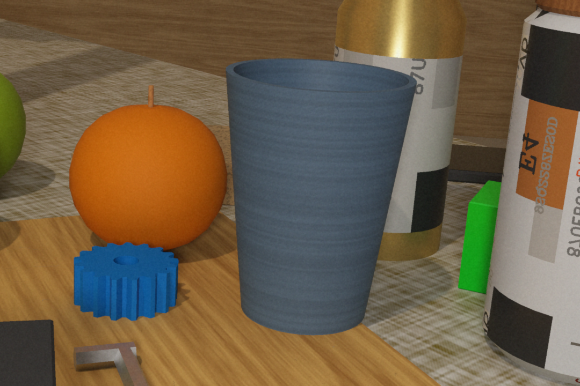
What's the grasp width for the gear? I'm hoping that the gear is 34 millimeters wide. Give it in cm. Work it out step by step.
Distance from the camera ≈ 38.6 cm
Edge pixels: (73, 281), (177, 281)
Size in the image = 177 − 73 = 104 px
Focal length ≈ 930 px
Real size = distance from the camera × size in the image / focal length = 38.6 × 104 / 930 = 4.3 cm
